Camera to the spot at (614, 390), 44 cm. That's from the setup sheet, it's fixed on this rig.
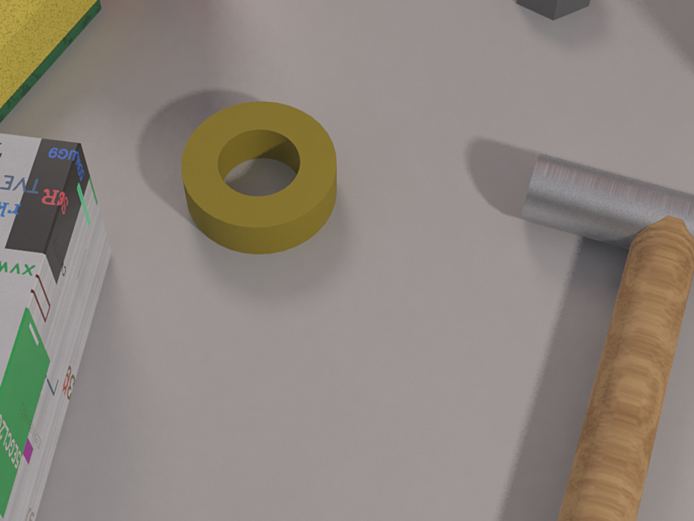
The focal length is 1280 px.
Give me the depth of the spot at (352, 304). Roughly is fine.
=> 48 cm
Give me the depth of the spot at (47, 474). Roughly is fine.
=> 45 cm
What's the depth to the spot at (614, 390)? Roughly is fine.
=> 44 cm
